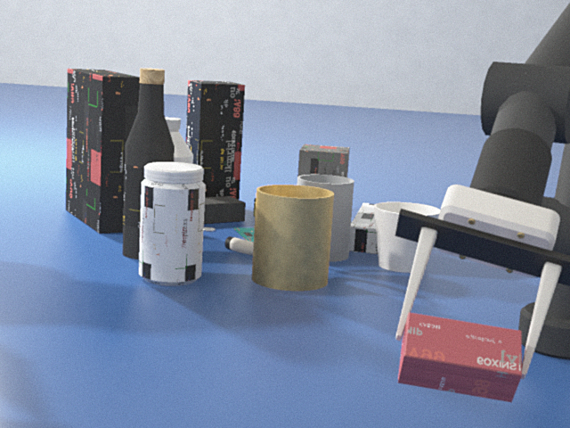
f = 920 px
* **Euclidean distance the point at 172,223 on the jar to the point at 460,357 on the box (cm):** 51
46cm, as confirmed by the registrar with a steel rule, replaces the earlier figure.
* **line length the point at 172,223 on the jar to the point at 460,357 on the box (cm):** 46
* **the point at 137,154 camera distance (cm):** 99
